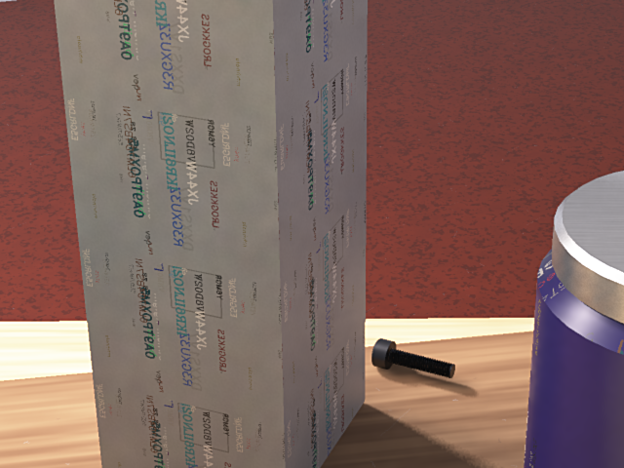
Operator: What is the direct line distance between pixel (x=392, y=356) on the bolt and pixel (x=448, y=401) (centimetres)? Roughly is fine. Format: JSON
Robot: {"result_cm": 3}
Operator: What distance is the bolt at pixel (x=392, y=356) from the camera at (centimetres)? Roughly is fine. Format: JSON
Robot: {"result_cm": 54}
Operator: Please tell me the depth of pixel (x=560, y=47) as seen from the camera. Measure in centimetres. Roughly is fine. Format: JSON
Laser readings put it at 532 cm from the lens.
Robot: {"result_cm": 532}
